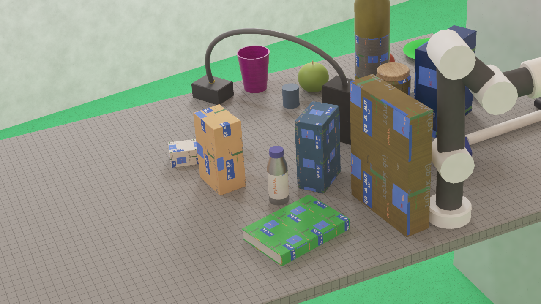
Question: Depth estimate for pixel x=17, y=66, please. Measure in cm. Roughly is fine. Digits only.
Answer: 415

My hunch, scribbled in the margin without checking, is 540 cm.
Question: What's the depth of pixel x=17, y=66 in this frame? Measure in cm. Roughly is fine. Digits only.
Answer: 415

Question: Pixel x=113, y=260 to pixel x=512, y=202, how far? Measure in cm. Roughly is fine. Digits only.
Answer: 82

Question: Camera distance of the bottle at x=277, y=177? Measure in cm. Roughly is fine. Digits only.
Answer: 198

